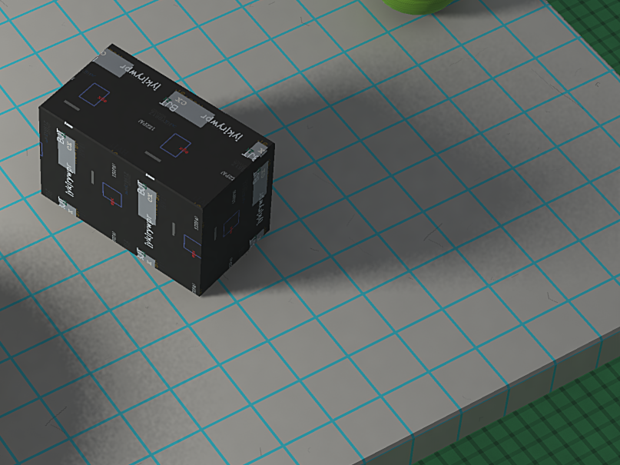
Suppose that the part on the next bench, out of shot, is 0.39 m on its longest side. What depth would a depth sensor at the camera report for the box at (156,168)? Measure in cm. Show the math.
True size ≈ 14.7 cm
Edge pixels: (49, 98), (262, 236)
Size in the image = √((262 − 49)² + (236 − 98)²) = 254 px
Focal length ≈ 2840 px
Depth = focal length × true size ÷ size in the image = 2840 × 14.7 ÷ 254 = 164.4 cm
